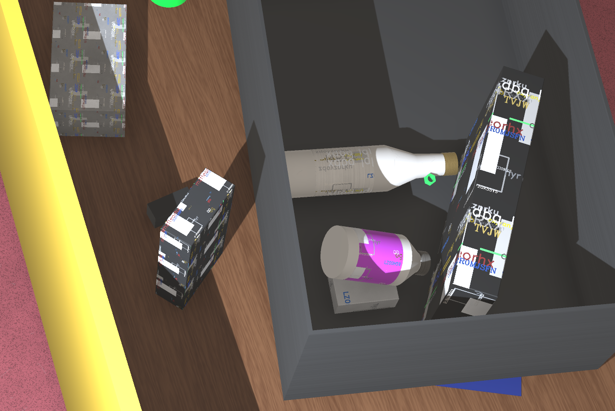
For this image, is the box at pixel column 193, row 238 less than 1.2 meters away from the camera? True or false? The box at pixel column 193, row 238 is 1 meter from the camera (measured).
True.
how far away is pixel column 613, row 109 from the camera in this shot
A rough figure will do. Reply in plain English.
2 meters.
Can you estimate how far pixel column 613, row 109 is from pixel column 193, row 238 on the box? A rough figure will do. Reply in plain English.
It comes to 1.1 meters.
